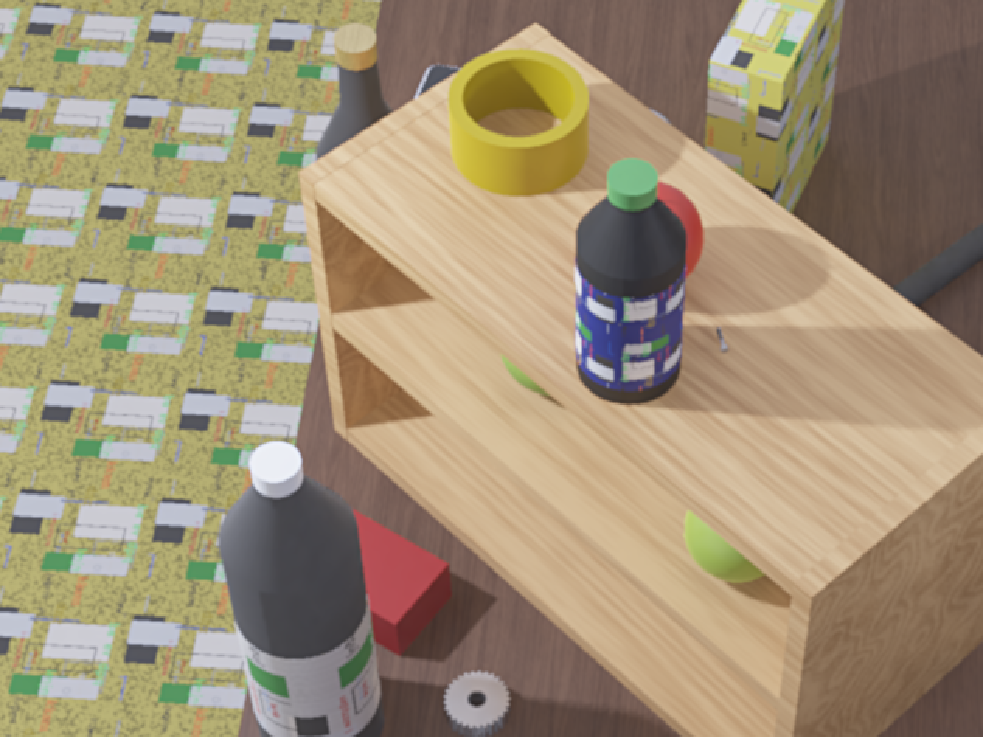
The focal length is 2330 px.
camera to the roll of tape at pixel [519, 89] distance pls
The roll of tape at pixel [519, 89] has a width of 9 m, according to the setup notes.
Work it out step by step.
9 m can't be right, so I'll go by the picture.
Actual size ≈ 9.2 cm
Opposite edges: (449, 122), (587, 122)
Size in the image = 587 − 449 = 138 px
Distance from the camera = focal length × actual size ÷ size in the image = 2330 × 9.2 ÷ 138 = 155.3 cm
